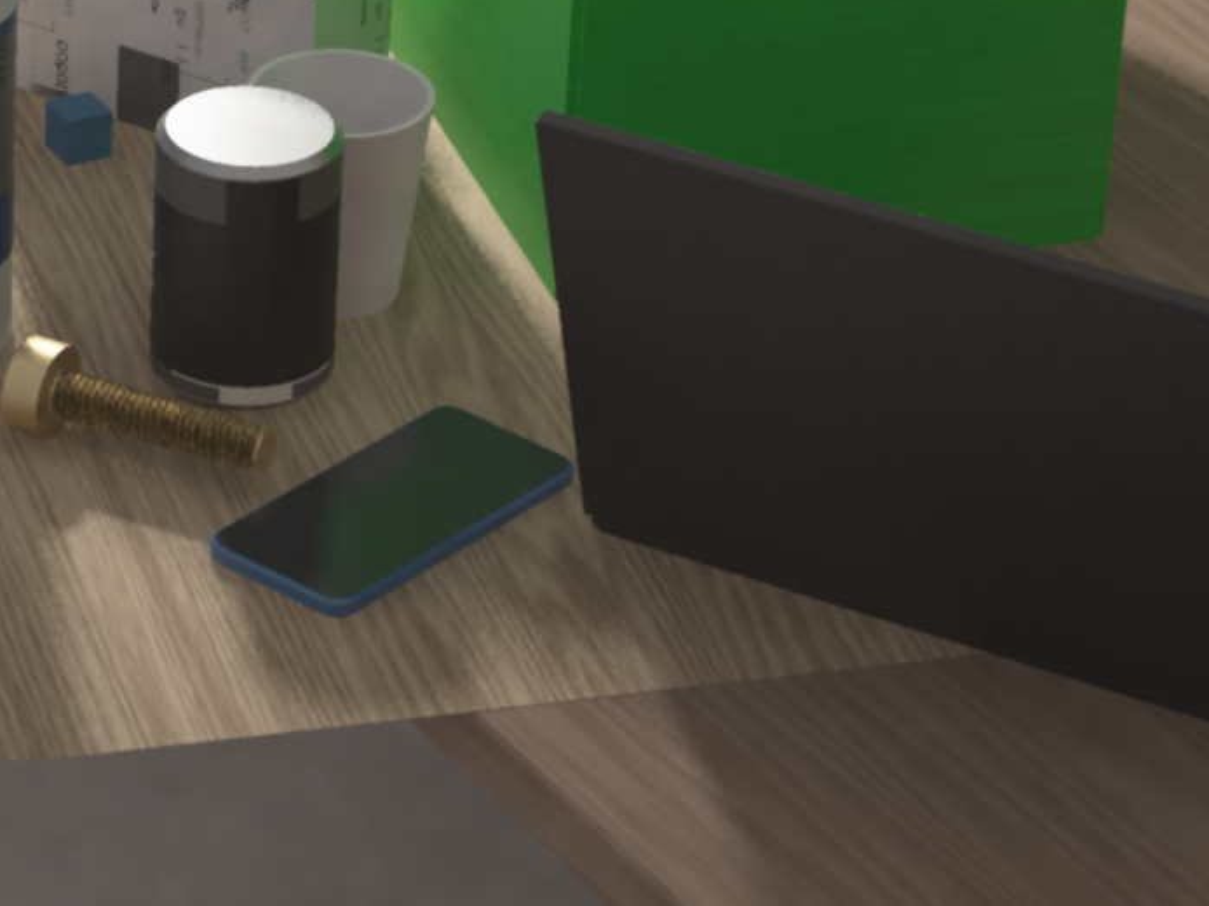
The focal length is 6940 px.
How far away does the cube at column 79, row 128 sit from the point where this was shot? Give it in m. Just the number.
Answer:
2.91
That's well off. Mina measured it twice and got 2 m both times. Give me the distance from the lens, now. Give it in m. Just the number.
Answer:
2
